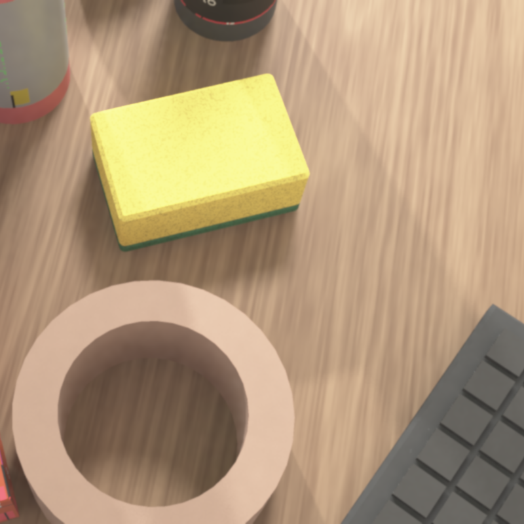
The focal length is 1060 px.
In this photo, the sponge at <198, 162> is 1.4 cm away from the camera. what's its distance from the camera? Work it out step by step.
1.4 cm can't be right, so I'll go by the picture.
Physical size ≈ 9.1 cm
Edges: (101, 184), (295, 137)
Size in pixels = √((295 − 101)² + (184 − 137)²) = 200 px
Depth = focal length × physical size / size in pixels = 1060 × 9.1 / 200 = 48.2 cm
